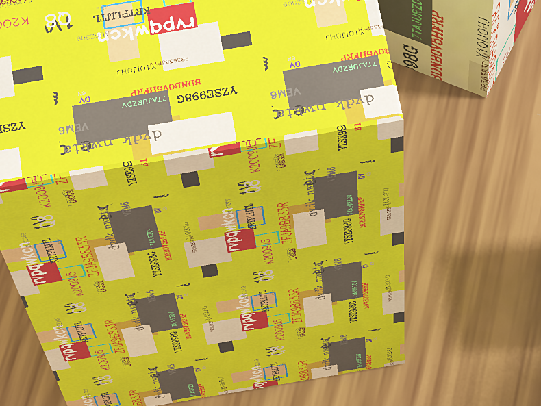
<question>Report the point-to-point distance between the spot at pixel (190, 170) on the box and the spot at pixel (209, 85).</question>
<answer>roughly 2.1 centimeters</answer>
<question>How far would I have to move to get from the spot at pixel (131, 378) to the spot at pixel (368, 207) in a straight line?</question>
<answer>roughly 10.8 centimeters</answer>
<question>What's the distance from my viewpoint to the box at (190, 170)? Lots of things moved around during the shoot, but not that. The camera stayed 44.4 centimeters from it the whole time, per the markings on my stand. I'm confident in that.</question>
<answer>44.4 centimeters</answer>
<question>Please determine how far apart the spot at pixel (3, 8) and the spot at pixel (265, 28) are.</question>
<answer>roughly 6.3 centimeters</answer>
